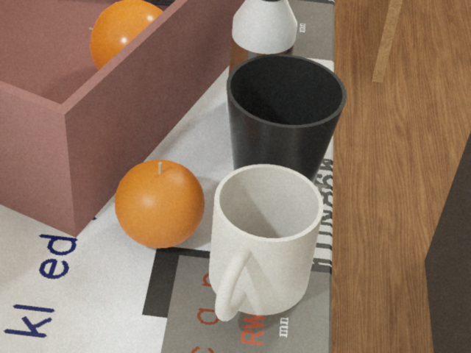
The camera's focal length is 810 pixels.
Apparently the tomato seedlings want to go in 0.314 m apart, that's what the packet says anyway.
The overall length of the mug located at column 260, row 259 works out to 0.105 m.
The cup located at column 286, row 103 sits 0.656 m from the camera.
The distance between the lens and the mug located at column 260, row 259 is 0.53 m.
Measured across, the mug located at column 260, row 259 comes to 0.071 m.
